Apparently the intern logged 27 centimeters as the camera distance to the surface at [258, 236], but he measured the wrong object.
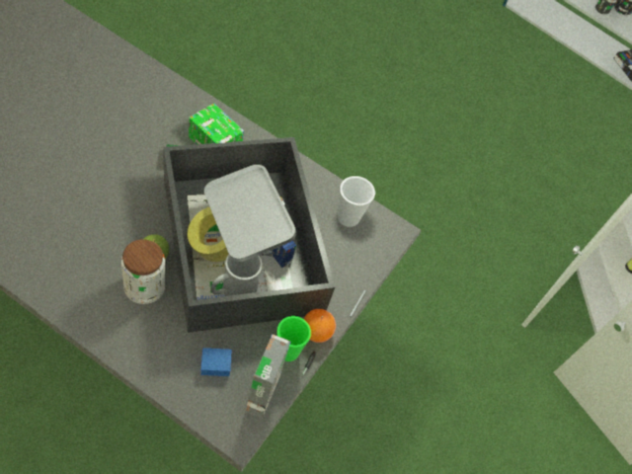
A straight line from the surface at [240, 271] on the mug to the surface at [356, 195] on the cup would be 34 centimeters long.
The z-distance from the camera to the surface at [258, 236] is 157 centimeters.
